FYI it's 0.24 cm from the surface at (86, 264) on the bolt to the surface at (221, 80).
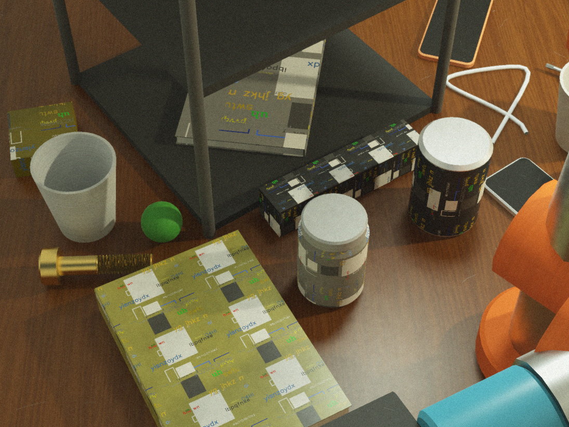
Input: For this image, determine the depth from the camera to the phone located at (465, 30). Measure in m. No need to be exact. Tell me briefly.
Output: The depth is 1.23 metres.
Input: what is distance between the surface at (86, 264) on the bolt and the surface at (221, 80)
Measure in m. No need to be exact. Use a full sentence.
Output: About 0.24 metres, going by the photo. Is 0.24 cm a typo?
